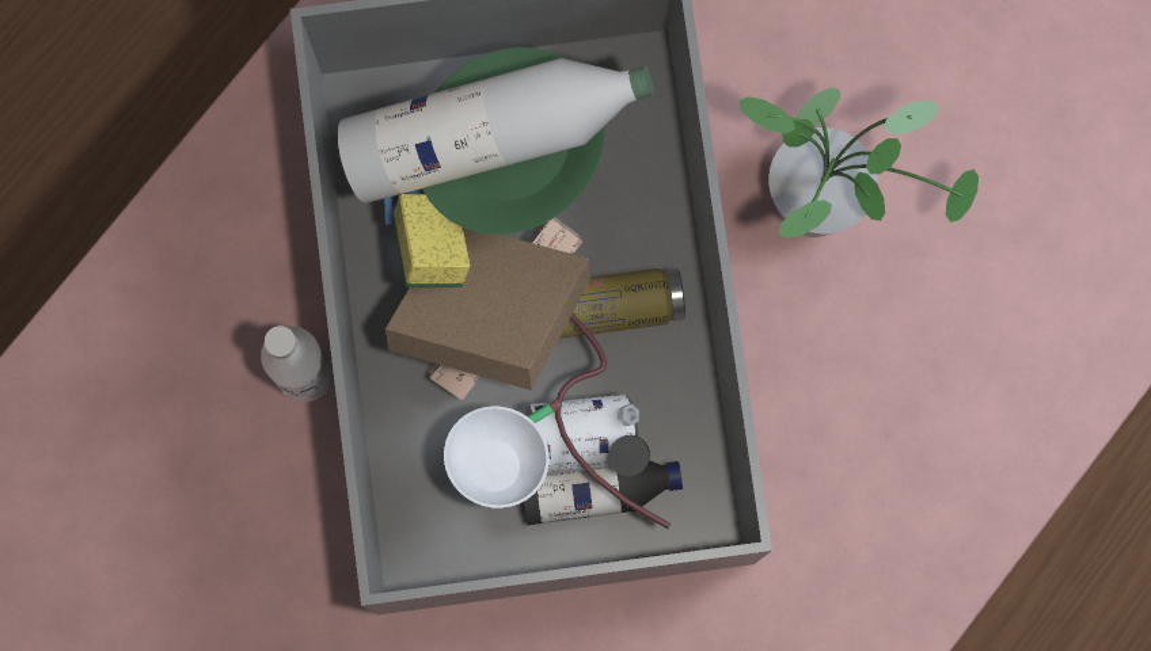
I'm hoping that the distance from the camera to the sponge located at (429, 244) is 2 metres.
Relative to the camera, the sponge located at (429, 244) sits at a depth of 2.4 metres.
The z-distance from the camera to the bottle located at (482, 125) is 2.3 metres.
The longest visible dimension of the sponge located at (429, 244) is 0.1 metres.
